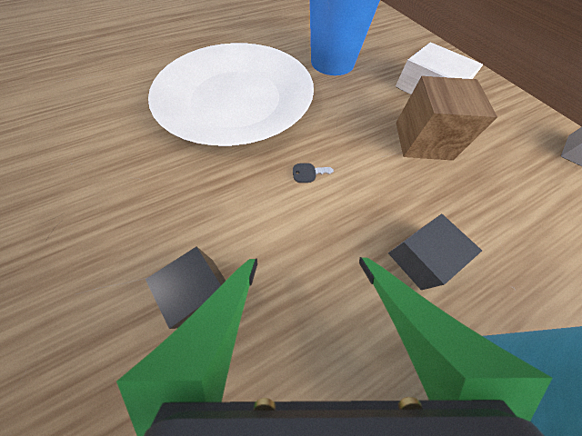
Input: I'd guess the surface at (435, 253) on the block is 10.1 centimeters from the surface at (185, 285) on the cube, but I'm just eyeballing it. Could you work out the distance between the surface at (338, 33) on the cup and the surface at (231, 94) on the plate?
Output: Approx. 14 centimeters.
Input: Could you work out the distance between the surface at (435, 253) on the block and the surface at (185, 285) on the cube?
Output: Approx. 16.7 centimeters.
